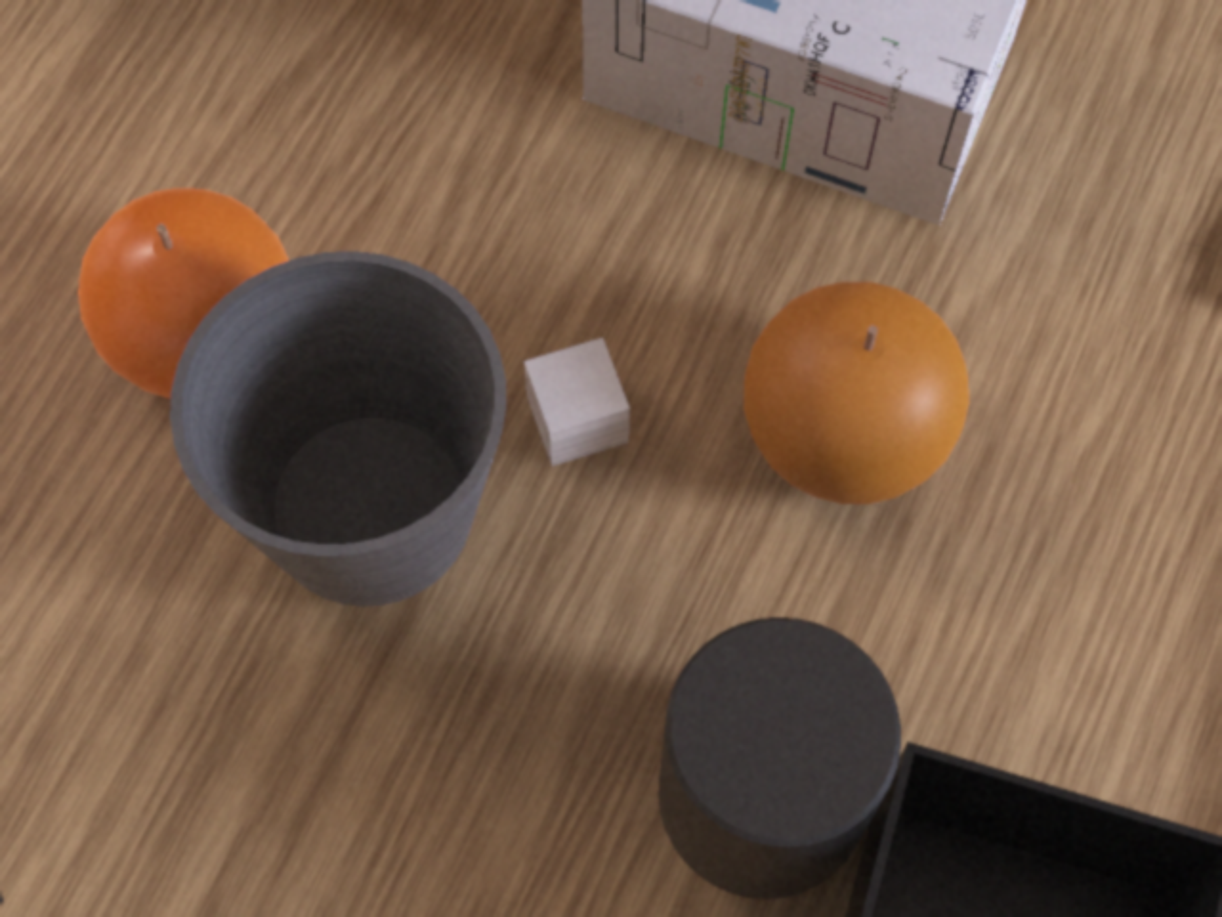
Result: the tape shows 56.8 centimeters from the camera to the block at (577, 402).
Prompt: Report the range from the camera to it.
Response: The depth is 56.8 centimeters.

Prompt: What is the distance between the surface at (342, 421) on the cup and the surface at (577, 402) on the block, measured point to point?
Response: I get 7.2 centimeters.

